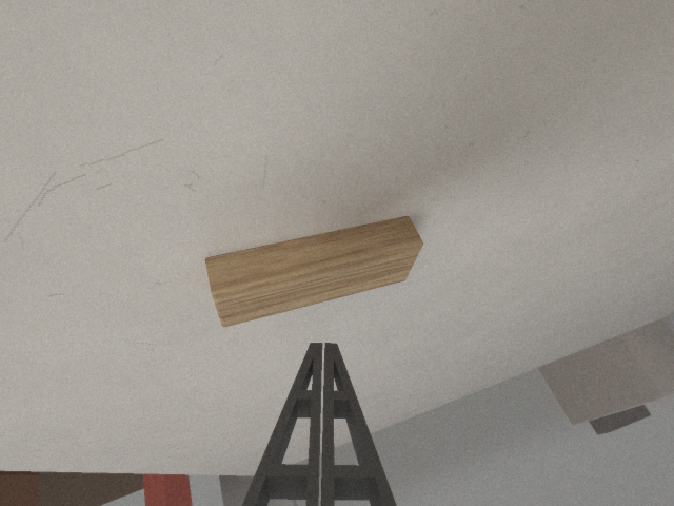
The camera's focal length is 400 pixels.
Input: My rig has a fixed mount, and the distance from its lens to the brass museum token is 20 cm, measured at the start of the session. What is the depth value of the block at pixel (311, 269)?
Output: About 17.4 cm.
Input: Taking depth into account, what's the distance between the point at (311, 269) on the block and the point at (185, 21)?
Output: About 10.4 cm.
